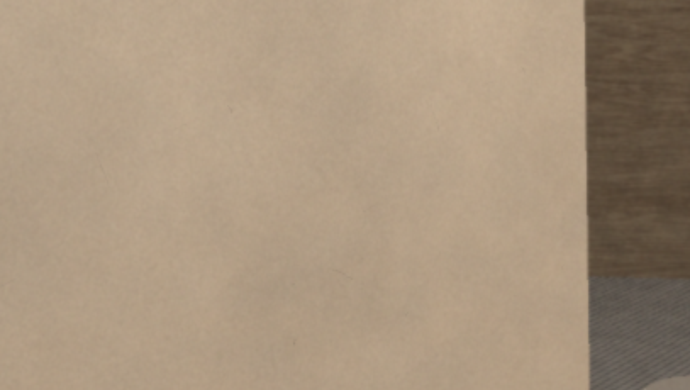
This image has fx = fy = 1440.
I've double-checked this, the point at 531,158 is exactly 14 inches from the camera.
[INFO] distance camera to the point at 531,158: 14 inches.
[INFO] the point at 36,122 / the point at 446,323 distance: 4.6 inches.
